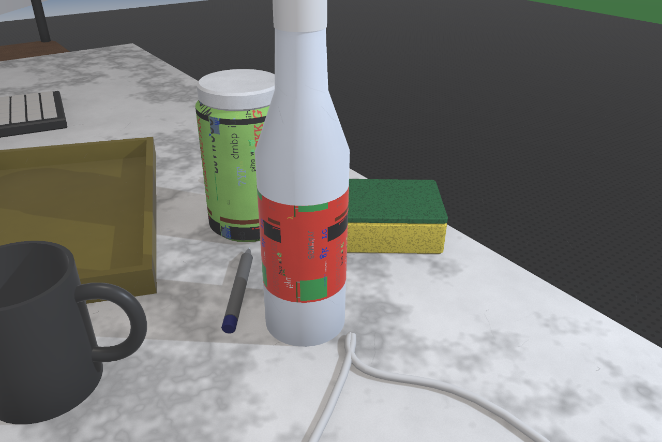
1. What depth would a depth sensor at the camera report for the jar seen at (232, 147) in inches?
~18.2 in
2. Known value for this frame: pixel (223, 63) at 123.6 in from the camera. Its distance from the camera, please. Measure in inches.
123.6 in
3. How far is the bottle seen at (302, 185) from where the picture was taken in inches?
~12.8 in
